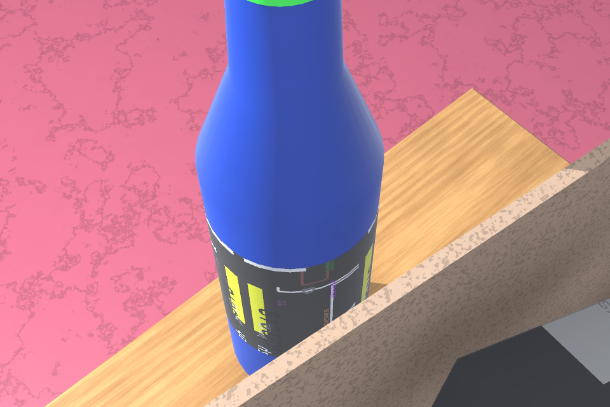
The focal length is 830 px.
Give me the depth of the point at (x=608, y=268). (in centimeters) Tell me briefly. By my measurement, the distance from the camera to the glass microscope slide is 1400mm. The camera is 33 centimetres from the point at (x=608, y=268).
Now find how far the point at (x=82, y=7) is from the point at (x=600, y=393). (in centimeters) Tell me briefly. My estimate is 177.2 centimetres.
